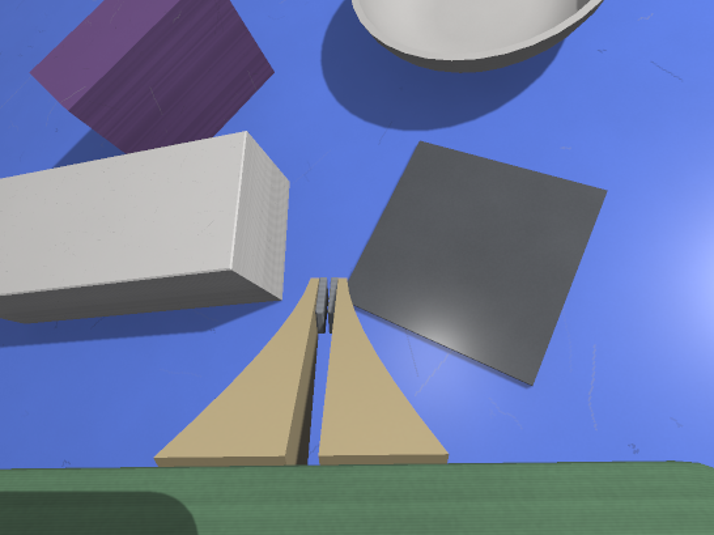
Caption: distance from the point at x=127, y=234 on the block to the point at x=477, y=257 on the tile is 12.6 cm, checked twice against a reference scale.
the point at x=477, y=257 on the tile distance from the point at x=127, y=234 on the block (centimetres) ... 12.6
